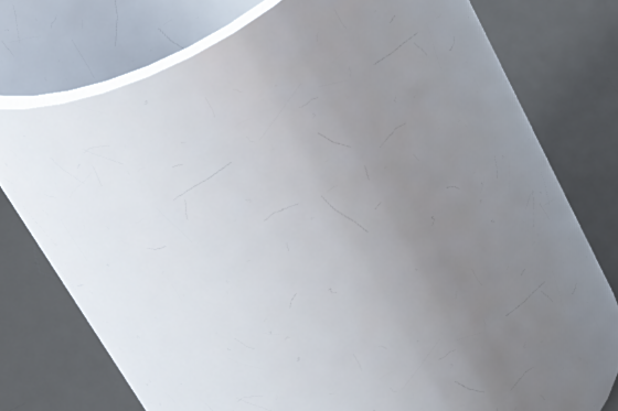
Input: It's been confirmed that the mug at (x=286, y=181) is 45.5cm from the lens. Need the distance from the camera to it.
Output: 45.5cm
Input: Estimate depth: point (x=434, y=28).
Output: about 46.9cm
